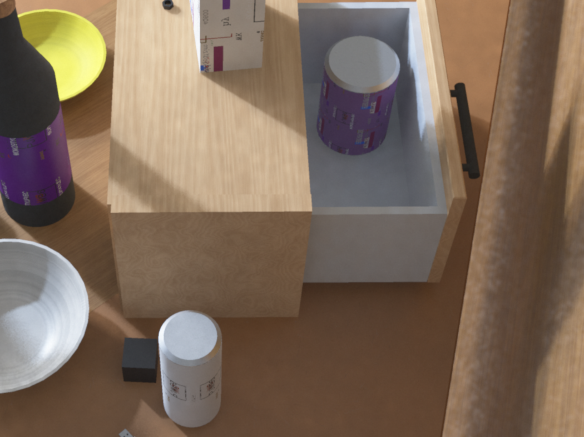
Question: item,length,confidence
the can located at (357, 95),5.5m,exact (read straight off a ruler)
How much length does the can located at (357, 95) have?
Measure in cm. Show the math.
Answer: 5.5m can't be right, so I'll go by the picture.
Distance: about 118.1 cm
Edges: (344, 154), (367, 37)
Apparent size = sqrt((367 - 344)^2 + (154 - 37)^2) = 119 px
Focal length: about 1170 px
Real size = distance * apparent size / focal length = 118.1 * 119 / 1170 = 12.0 cm
